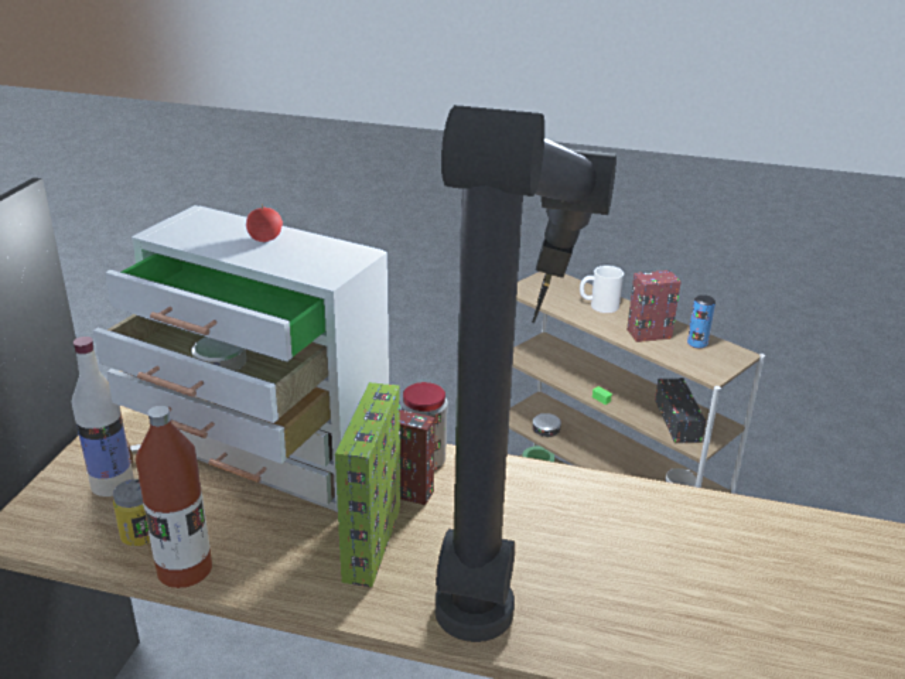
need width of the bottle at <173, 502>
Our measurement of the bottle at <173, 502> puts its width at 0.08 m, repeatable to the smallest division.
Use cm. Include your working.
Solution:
True span ≈ 8.0 cm, as given
So the width is 8.0 cm.
